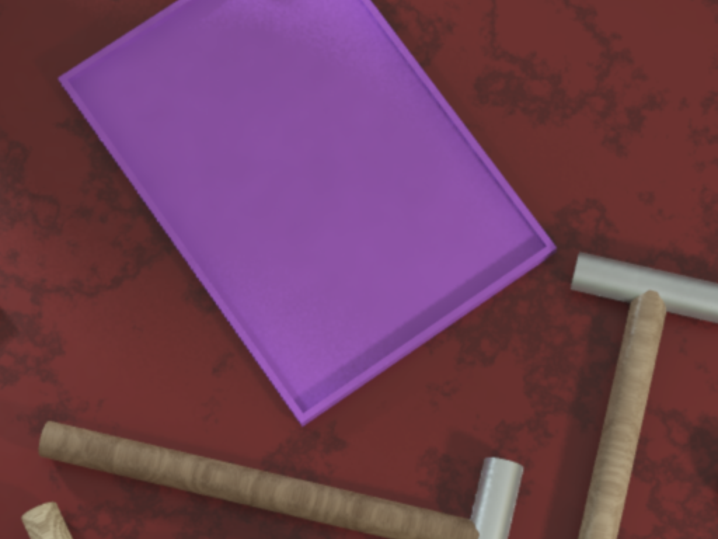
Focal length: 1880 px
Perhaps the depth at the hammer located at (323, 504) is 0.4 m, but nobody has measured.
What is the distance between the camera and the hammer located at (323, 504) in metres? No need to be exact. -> 1.3 m
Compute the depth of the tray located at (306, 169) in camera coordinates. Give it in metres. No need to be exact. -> 1.3 m
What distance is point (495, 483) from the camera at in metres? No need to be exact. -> 1.3 m
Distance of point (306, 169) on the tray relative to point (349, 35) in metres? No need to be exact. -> 0.1 m
